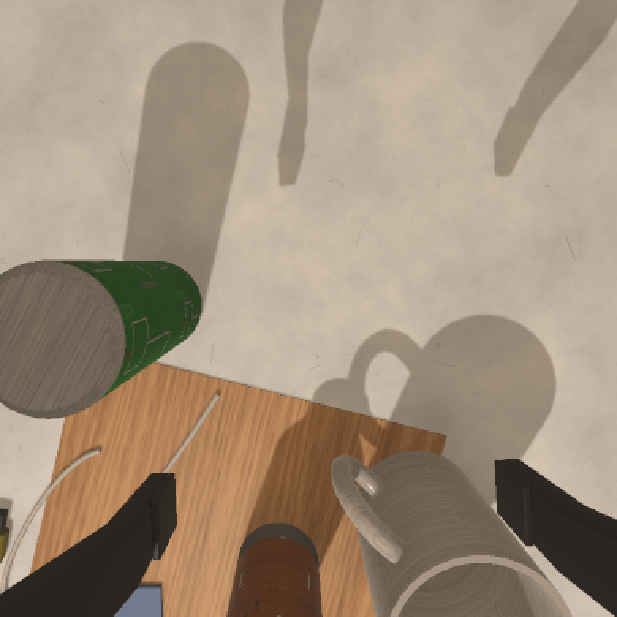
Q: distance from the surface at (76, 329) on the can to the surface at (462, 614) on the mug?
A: ~244 millimeters.
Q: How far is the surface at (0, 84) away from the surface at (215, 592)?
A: ~338 millimeters.
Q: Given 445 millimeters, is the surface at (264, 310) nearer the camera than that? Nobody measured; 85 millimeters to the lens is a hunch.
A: Yes.
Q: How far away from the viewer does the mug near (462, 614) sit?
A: ~259 millimeters.
